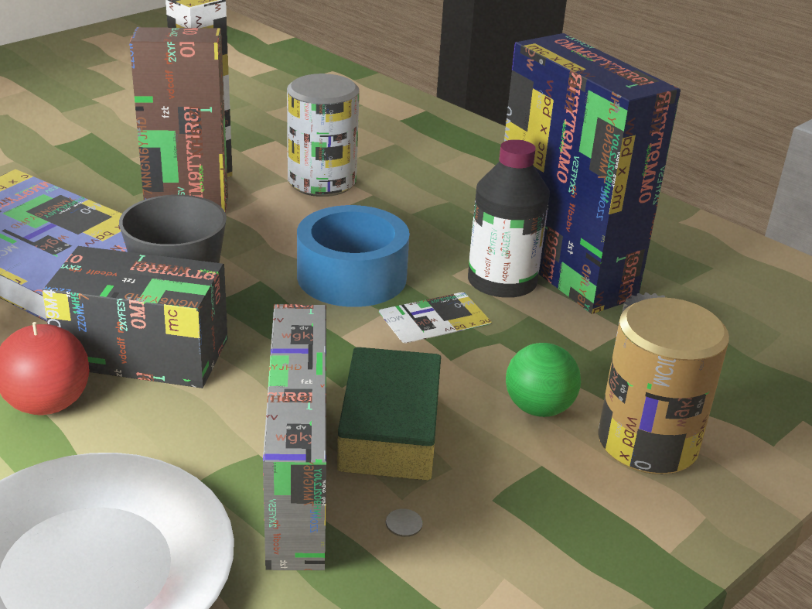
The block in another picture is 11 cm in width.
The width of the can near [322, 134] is 7.1 cm.
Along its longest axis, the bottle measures 14.1 cm.
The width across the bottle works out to 6.3 cm.
